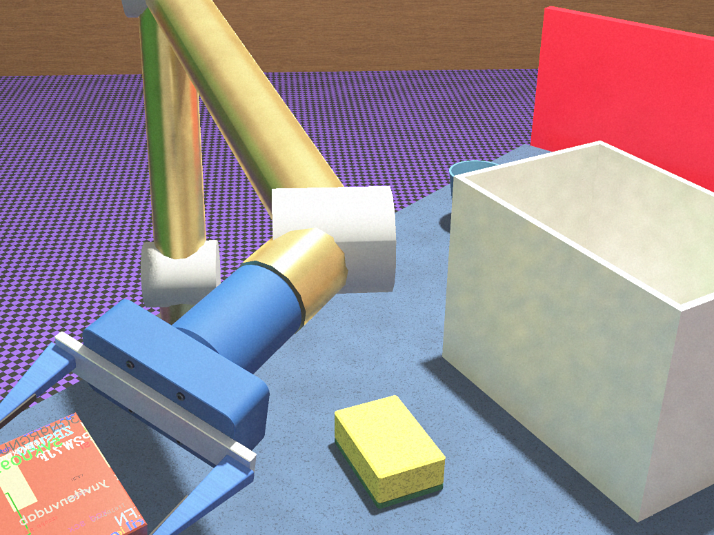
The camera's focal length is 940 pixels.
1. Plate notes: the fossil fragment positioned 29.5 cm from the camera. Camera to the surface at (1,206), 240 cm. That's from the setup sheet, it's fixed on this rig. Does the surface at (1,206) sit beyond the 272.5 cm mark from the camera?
No
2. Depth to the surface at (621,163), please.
82.3 cm
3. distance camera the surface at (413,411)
79 cm
